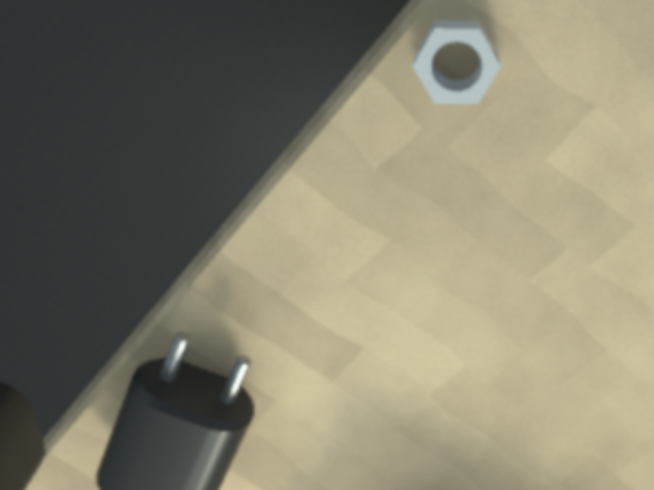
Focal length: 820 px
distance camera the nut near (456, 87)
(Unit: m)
0.21
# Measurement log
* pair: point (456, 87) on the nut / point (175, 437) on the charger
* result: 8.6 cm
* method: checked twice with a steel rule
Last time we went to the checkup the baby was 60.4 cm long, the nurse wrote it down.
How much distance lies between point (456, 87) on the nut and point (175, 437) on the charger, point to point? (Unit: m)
0.086
